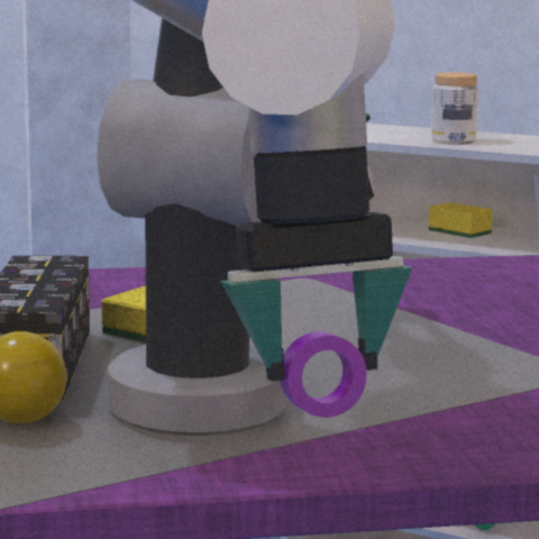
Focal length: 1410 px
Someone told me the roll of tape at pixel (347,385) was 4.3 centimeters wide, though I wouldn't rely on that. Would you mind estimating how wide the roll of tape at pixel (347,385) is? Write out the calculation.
Distance ~ 83.8 cm
Edges: (285, 368), (365, 381)
Size in the image = sqrt((365 - 285)**2 + (381 - 368)**2) = 81 px
Physical size = distance * size in the image / focal length = 83.8 * 81 / 1410 = 4.8 cm
